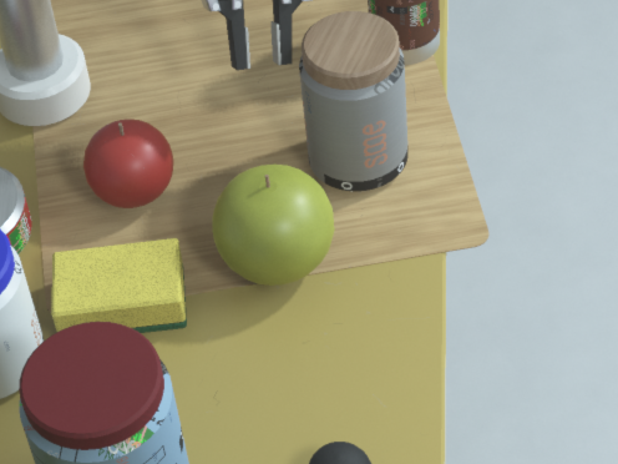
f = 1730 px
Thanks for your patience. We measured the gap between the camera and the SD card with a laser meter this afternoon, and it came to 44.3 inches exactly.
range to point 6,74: 50 inches
